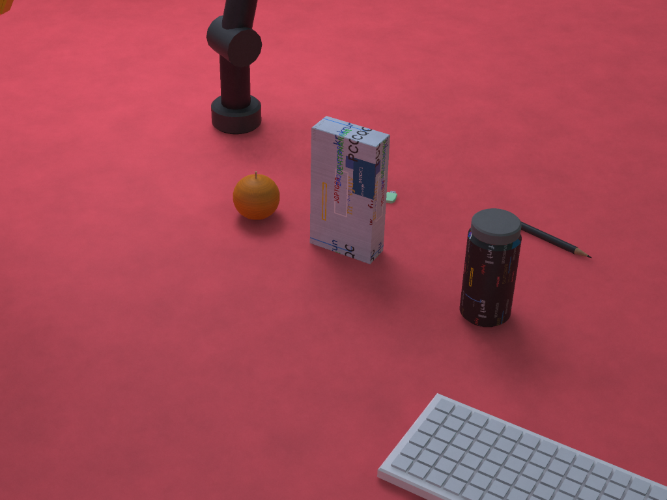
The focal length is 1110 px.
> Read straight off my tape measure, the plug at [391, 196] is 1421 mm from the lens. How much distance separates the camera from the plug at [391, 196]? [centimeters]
142.1cm
